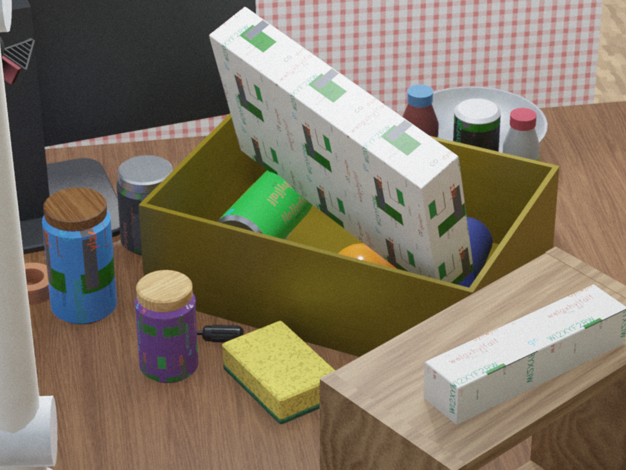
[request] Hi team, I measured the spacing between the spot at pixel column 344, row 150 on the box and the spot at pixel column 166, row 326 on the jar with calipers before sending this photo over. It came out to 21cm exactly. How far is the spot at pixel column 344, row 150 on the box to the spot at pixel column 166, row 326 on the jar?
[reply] 21cm
